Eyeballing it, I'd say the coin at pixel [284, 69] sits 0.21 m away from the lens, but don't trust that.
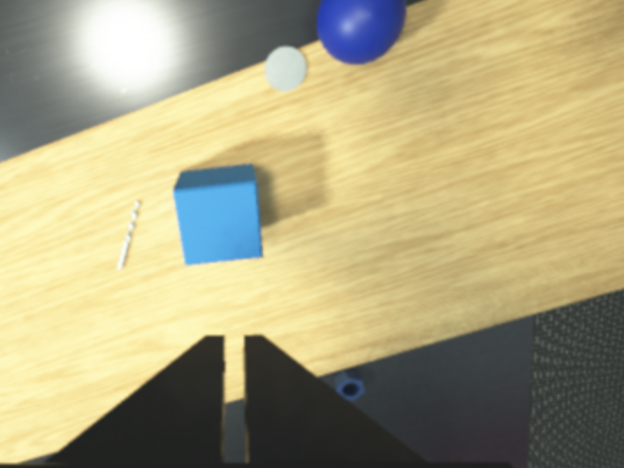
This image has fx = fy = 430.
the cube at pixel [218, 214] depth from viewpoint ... 0.224 m.
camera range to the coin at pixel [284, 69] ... 0.244 m.
